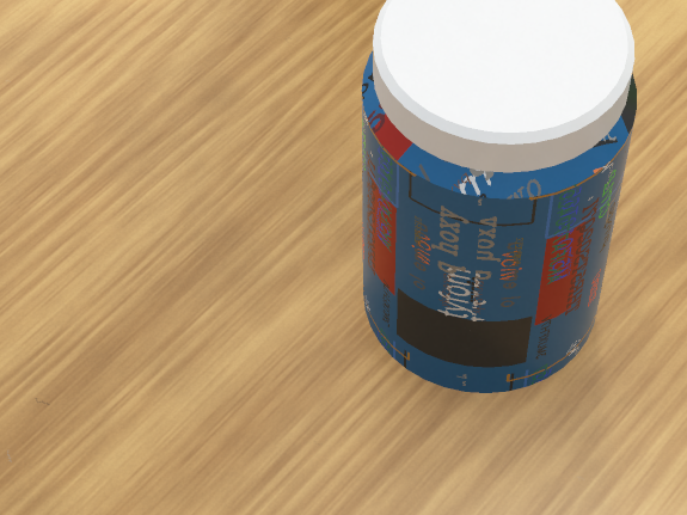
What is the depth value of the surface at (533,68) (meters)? 0.411 m
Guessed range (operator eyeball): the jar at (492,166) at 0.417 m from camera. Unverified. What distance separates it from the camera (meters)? 0.408 m
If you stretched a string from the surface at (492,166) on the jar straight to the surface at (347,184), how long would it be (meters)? 0.141 m
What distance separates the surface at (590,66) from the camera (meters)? 0.412 m
